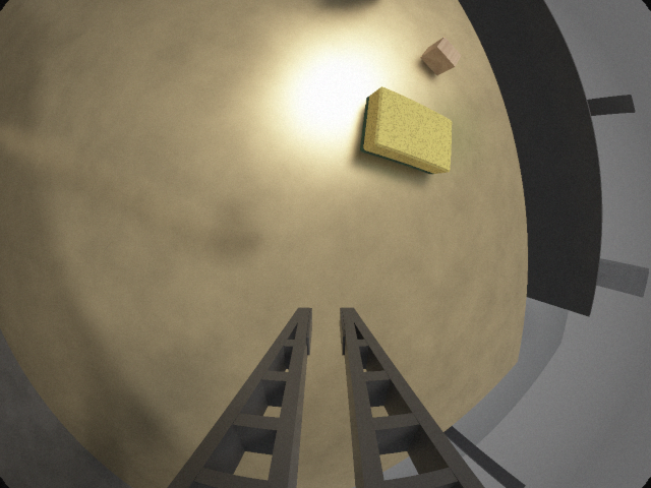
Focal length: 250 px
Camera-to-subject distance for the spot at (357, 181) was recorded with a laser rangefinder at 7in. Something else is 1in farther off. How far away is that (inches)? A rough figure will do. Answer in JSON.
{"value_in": 8}

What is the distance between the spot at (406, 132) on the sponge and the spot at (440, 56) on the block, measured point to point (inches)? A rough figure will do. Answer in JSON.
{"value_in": 4}

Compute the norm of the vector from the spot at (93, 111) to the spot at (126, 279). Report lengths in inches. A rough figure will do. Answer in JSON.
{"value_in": 5}

